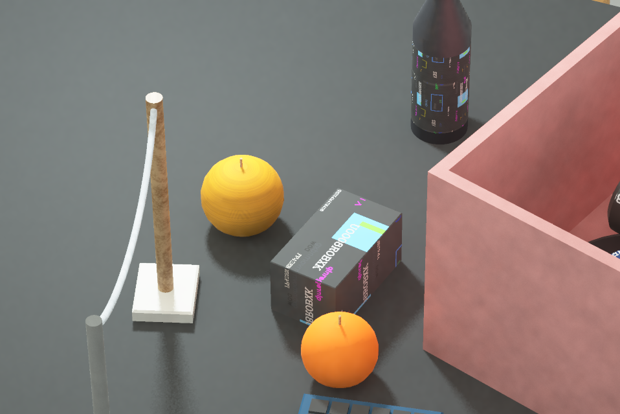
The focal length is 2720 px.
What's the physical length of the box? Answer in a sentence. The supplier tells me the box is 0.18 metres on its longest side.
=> You said it's 0.18 metres.
